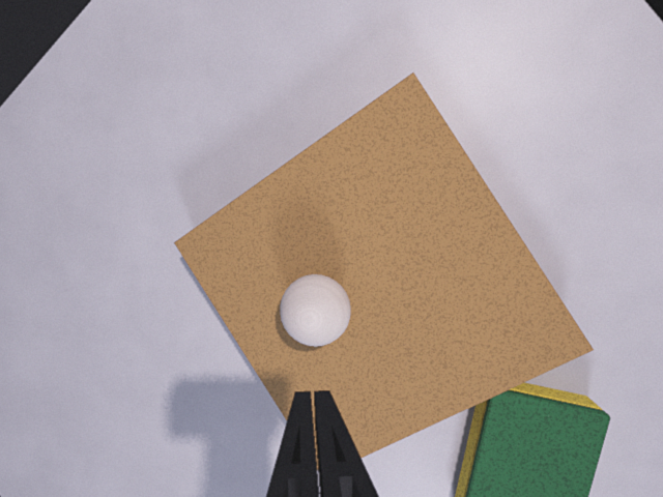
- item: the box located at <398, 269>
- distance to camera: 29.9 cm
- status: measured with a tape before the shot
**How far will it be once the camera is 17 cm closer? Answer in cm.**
12.9

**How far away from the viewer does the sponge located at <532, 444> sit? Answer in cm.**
31.9

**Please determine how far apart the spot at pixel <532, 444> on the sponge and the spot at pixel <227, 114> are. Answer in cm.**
39.3

